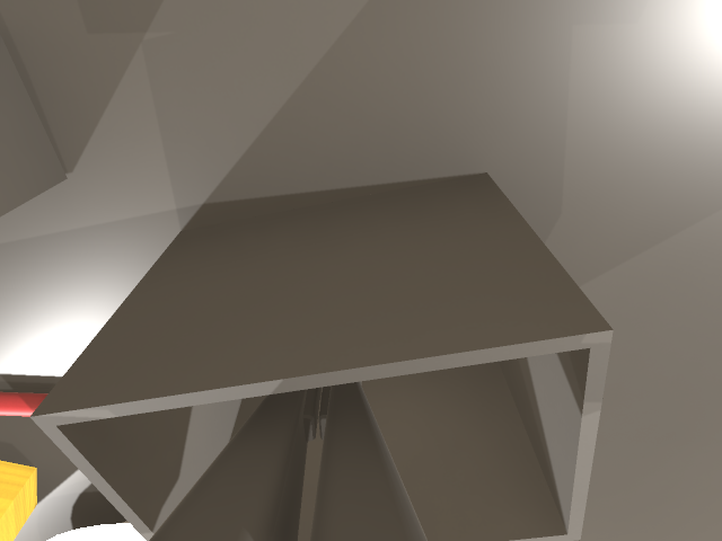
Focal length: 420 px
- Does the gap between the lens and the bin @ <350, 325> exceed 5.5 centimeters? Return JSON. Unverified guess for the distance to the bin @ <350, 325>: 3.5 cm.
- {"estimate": true}
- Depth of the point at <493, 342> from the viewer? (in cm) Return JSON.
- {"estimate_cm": 6.5}
